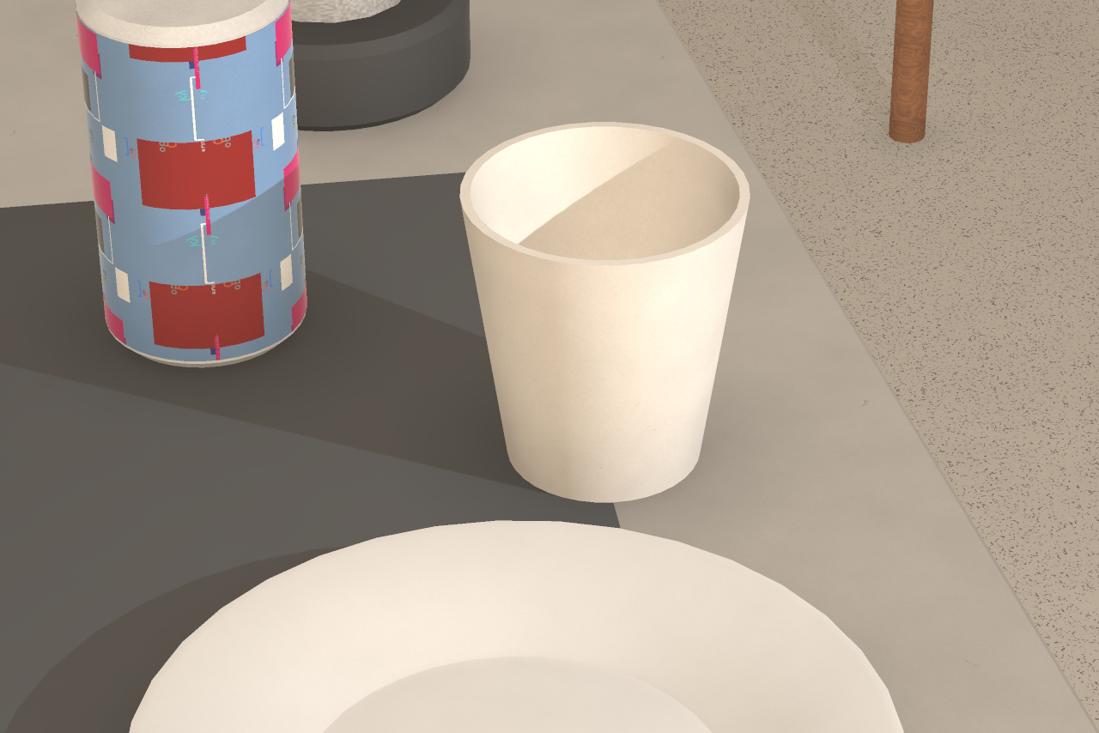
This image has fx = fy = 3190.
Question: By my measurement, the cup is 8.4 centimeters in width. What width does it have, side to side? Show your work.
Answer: True size = 8.4 cm (as stated)
There's nothing to calculate: the width is 8.4 cm.
